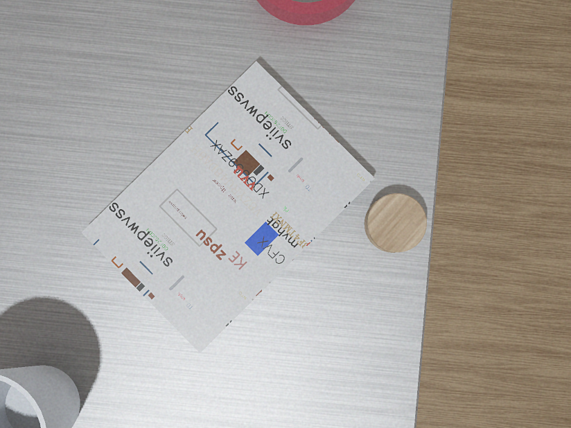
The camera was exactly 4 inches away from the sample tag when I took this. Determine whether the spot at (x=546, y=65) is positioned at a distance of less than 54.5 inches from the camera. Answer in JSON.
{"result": true}
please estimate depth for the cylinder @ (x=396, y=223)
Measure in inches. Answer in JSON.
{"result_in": 19.5}
